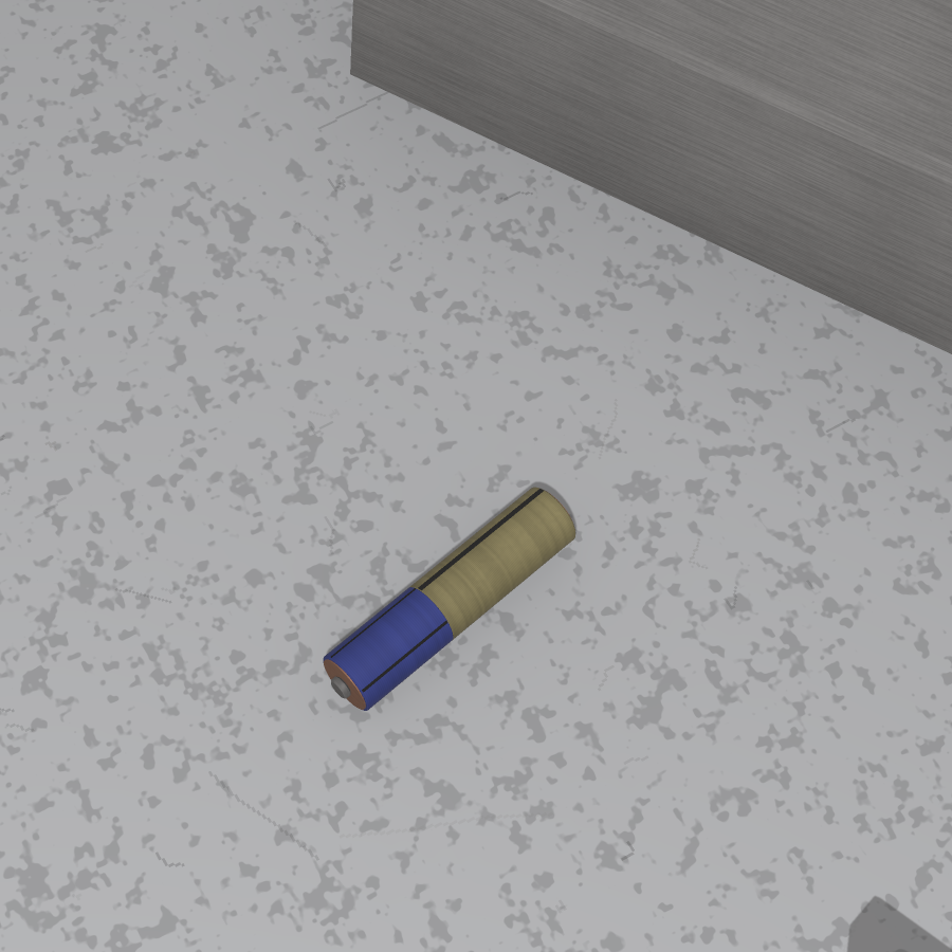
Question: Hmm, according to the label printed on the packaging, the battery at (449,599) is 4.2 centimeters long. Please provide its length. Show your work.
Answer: True span ≈ 4.2 cm (your figure)
Answer: 4.2 cm
